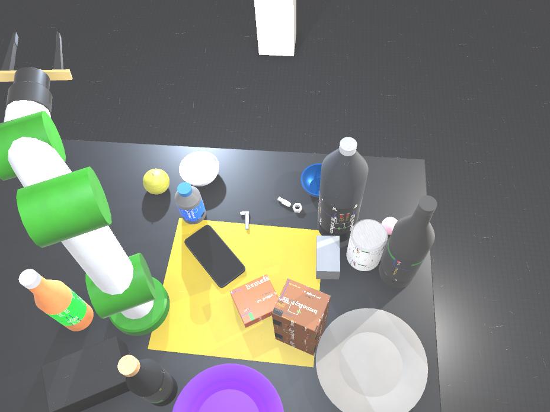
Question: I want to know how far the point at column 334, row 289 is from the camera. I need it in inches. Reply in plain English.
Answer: Maybe 42.2 inches.

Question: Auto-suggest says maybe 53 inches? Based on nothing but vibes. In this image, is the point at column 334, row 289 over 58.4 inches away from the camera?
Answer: No.

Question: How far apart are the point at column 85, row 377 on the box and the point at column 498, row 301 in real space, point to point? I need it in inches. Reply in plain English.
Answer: That's roughly 51.5 inches.

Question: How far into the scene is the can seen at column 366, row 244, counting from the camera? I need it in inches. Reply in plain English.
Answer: Maybe 39.3 inches.

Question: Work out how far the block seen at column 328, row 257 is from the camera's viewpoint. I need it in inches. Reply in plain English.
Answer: 41.7 inches.

